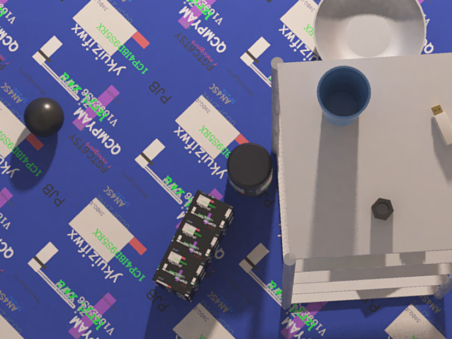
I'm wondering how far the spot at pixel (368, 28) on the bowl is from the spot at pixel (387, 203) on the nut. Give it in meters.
0.79 m or so.
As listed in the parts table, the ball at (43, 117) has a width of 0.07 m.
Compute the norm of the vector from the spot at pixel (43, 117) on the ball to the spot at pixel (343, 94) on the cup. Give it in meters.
It comes to 0.84 m.
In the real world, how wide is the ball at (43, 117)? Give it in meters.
0.07 m wide.
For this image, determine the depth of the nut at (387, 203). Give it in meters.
The camera is 2.66 m from the nut at (387, 203).
